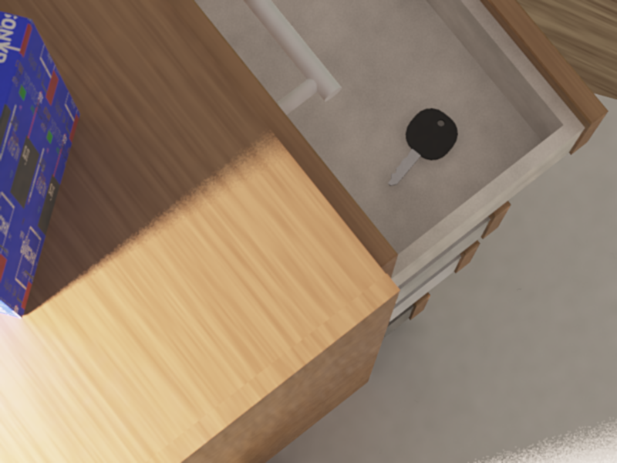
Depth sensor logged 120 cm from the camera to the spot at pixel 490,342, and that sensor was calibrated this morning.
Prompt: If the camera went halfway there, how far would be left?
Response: 60 cm

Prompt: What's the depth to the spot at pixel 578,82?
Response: approximately 89.5 cm

